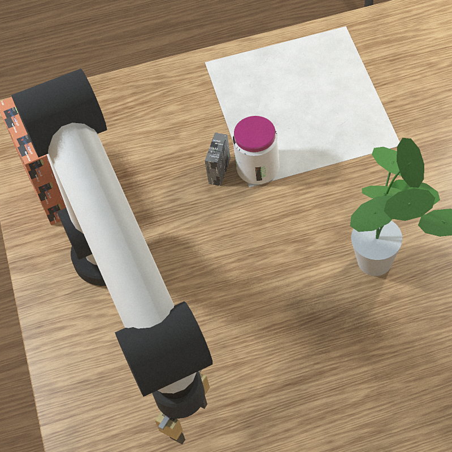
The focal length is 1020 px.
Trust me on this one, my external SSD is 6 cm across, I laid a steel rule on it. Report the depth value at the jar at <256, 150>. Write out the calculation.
Physical size ≈ 8.5 cm
Opposite edges: (234, 151), (278, 148)
Size in the image = √((278 - 234)² + (151 - 148)²) = 44 px
Depth = focal length × physical size / size in the image = 1020 × 8.5 / 44 = 197.0 cm
